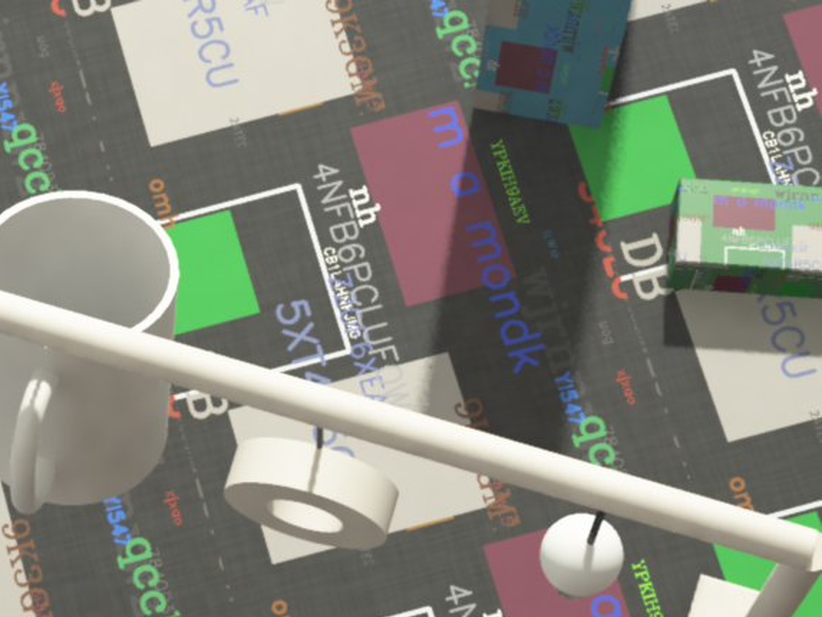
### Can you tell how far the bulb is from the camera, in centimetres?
106.7 centimetres

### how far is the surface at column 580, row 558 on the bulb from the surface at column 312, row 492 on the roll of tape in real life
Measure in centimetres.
10.7 centimetres

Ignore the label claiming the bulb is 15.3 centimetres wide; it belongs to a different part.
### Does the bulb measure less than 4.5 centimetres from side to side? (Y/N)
Y

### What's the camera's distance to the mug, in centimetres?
108.1 centimetres

